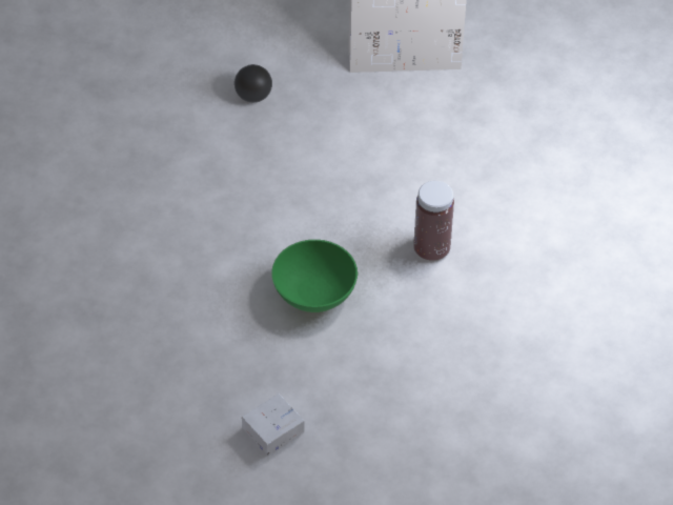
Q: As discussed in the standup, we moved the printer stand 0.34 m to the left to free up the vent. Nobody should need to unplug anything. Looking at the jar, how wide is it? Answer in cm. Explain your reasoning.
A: Depth ~ 367.2 cm
Opposite edges: (416, 219), (452, 221)
Apparent size = sqrt((452 - 416)**2 + (221 - 219)**2) = 36 px
Focal length ~ 2270 px
Actual size = depth * apparent size / focal length = 367.2 * 36 / 2270 = 5.8 cm
